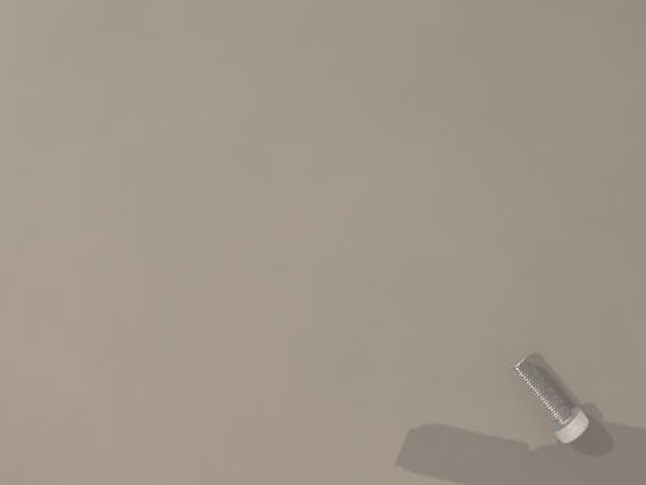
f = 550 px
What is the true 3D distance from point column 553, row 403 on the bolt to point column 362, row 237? Approximately 8.3 cm.
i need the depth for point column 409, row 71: Approximately 19.4 cm.
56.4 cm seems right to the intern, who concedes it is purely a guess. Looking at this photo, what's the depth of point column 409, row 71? Approximately 19.4 cm.
